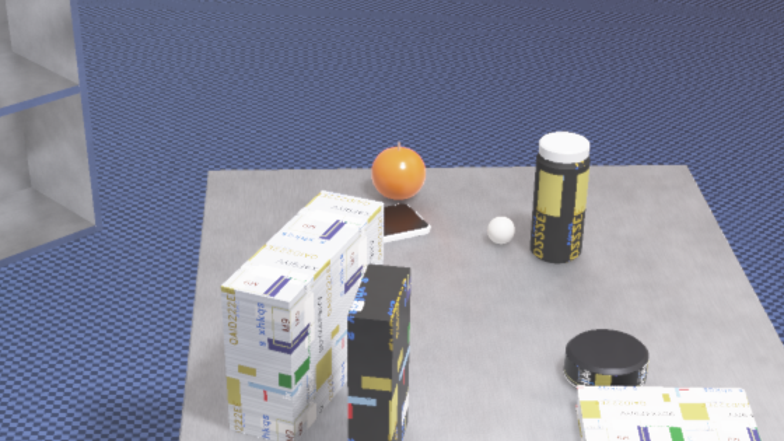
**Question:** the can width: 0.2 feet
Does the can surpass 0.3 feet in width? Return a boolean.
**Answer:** false

